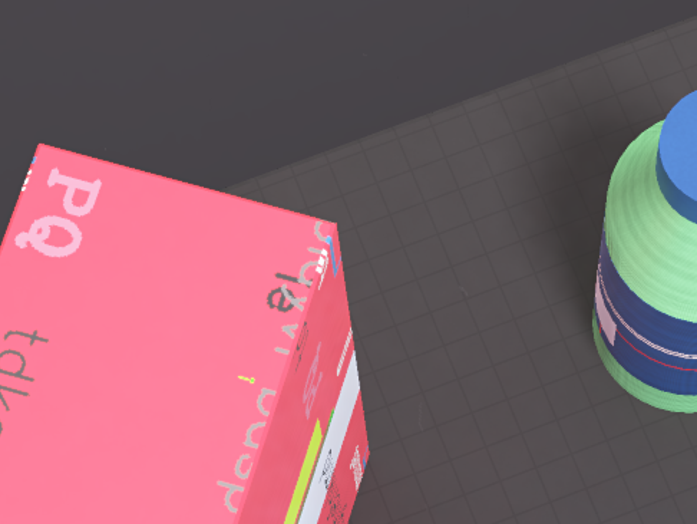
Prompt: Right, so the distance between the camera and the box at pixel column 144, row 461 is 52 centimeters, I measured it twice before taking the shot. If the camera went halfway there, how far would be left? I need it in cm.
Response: 26 cm.

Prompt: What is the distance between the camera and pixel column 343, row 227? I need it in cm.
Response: Around 71.7 cm.

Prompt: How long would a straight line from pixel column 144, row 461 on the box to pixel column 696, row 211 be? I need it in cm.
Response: Around 14.8 cm.

